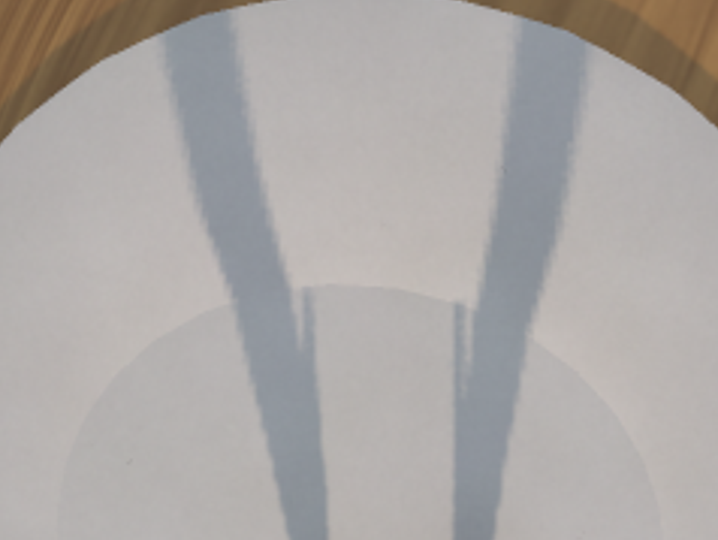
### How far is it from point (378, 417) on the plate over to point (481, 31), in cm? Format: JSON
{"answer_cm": 7.7}

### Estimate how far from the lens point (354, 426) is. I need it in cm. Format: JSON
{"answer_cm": 11.1}

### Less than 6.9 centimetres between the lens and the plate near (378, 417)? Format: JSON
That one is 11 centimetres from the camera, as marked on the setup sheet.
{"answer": false}

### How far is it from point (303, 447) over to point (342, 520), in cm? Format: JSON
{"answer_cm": 1.8}

